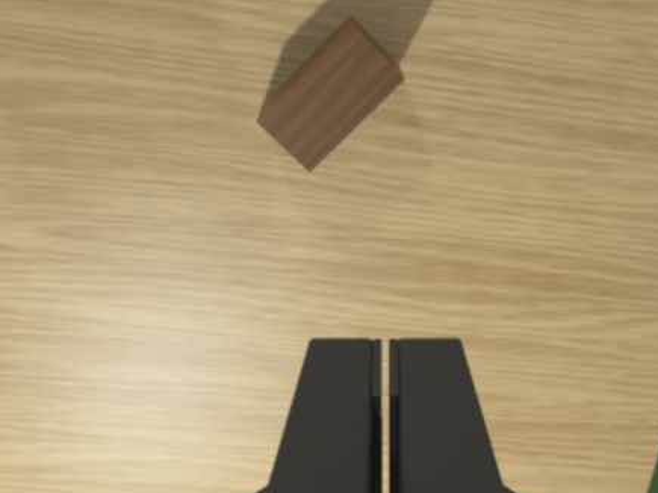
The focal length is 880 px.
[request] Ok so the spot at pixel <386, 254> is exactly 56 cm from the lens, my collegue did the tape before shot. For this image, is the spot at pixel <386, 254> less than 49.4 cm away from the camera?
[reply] no
